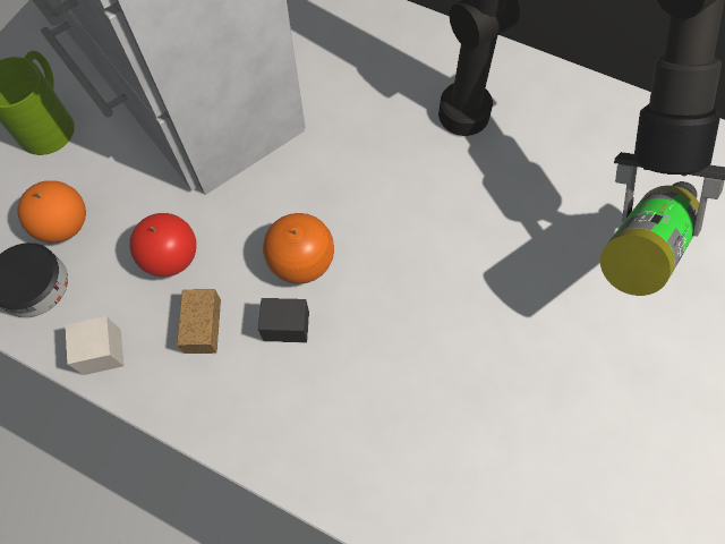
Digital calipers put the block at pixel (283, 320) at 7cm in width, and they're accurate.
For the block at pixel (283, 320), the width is 7cm.
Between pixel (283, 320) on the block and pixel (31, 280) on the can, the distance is 38.1cm.
